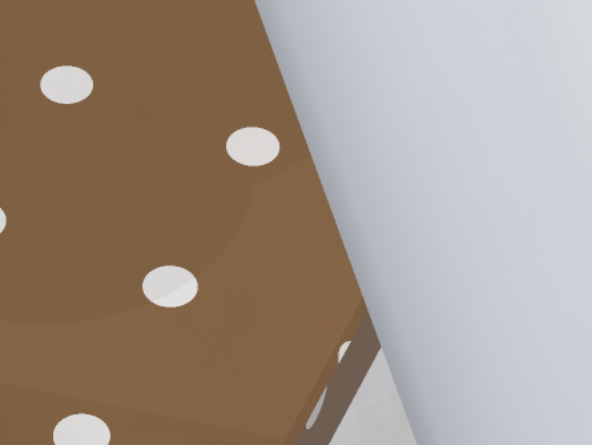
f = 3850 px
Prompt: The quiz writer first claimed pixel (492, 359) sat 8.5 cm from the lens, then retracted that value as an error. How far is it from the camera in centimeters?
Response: I'd say 46 cm.

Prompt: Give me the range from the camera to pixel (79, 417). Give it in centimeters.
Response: About 85.3 cm from the camera.

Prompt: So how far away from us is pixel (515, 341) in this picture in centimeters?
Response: It's 45.7 cm away.

